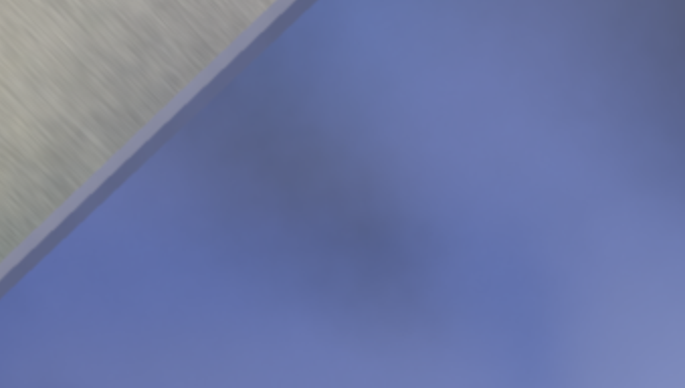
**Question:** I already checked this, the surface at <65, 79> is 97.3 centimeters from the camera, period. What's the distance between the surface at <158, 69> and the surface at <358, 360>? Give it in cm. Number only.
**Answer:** 84.3

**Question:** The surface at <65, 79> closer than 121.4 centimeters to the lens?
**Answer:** yes

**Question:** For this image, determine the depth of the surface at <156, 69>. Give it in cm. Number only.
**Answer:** 98.1

